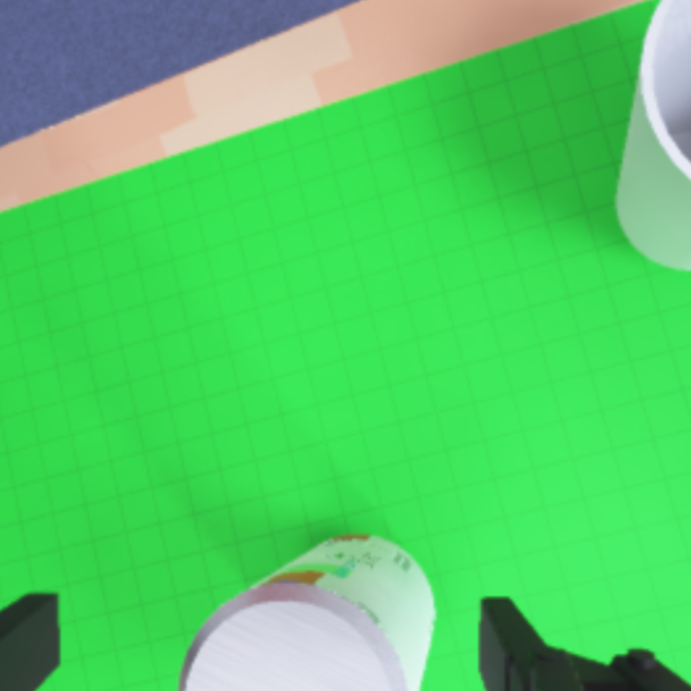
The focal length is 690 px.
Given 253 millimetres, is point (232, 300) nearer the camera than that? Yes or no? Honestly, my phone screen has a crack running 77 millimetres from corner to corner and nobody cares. No
